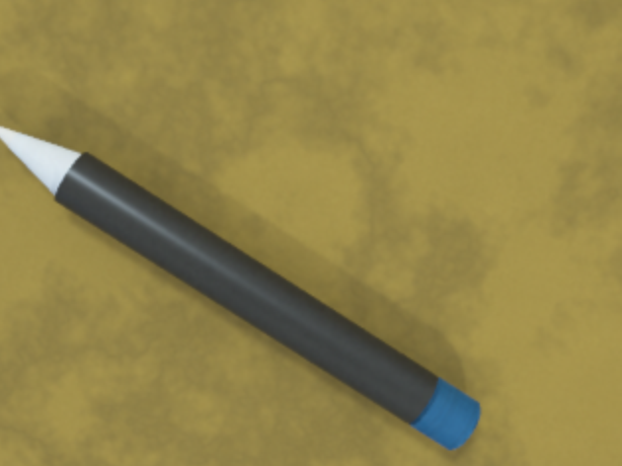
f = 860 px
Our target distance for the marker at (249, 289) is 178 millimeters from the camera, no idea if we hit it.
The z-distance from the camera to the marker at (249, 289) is 200 millimeters.
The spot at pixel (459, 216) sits 206 millimeters from the camera.
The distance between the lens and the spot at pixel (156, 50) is 204 millimeters.
